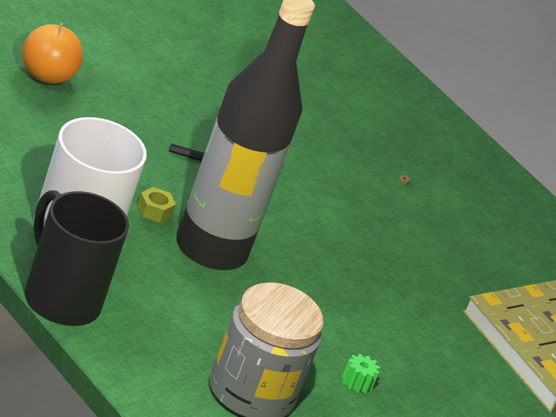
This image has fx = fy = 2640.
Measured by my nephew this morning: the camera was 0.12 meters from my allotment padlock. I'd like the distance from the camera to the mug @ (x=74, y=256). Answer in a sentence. The mug @ (x=74, y=256) has a depth from the camera of 2.45 meters.
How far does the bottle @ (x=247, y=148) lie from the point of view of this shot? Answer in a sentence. The depth of the bottle @ (x=247, y=148) is 2.54 meters.
